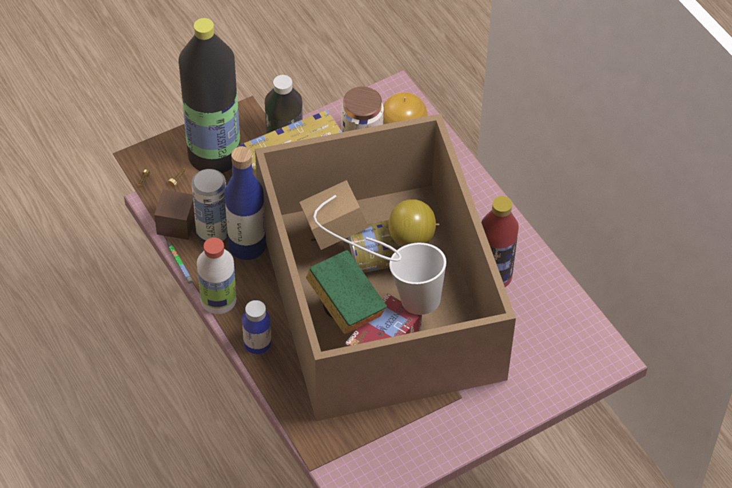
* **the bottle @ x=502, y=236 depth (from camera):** 9.4 feet
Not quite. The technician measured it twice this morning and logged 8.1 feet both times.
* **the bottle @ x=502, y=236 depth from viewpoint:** 8.1 feet
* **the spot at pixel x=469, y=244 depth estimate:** 8.2 feet
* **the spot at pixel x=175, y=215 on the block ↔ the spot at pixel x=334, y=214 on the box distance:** 0.7 feet
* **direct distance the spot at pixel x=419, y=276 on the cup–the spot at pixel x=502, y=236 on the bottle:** 0.4 feet
